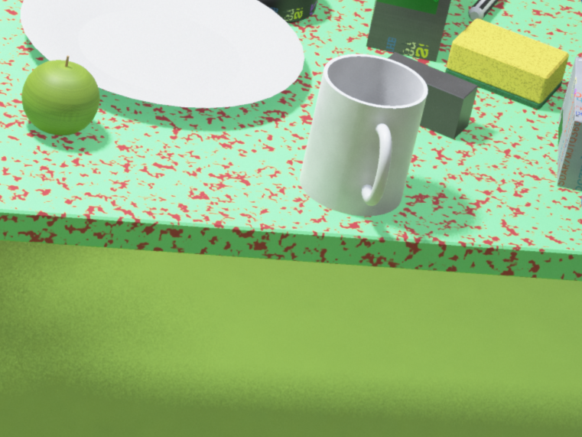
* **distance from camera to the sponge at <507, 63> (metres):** 2.95
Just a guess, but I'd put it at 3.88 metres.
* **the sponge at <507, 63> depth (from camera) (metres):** 2.95
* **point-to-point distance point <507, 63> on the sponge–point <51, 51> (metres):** 0.42
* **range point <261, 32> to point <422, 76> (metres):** 0.17
